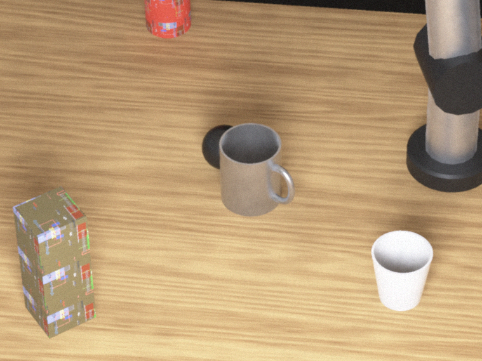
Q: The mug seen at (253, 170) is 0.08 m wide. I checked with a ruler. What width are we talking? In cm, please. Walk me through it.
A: Actual span ≈ 8.0 cm (given)
Answer: 8.0 cm
